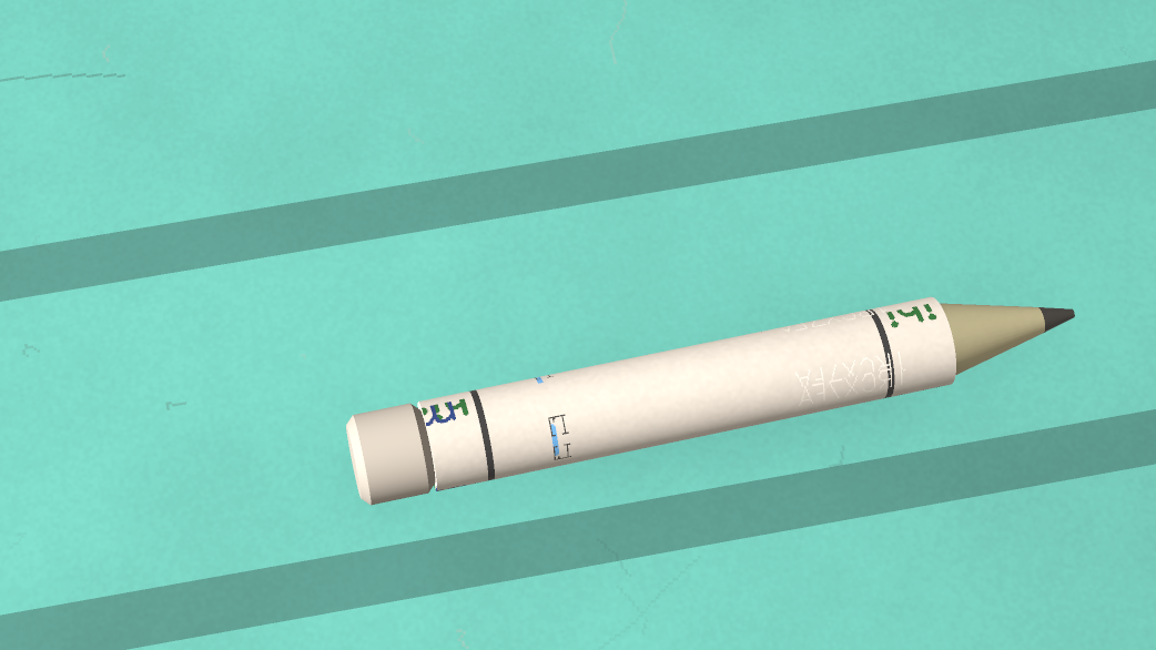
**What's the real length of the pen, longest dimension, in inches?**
Approximately 3.6 in

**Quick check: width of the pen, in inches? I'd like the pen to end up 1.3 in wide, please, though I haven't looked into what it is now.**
Approximately 0.4 in

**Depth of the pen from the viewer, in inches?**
Approximately 11.5 in

